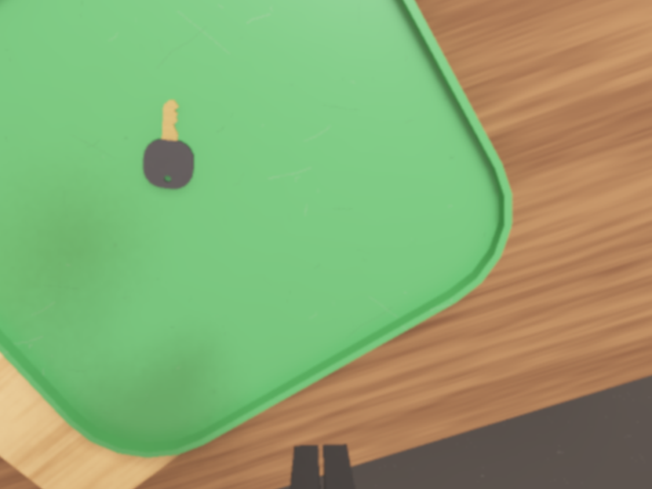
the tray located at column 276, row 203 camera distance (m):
0.374
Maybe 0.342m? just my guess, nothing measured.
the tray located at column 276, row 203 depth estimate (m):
0.374
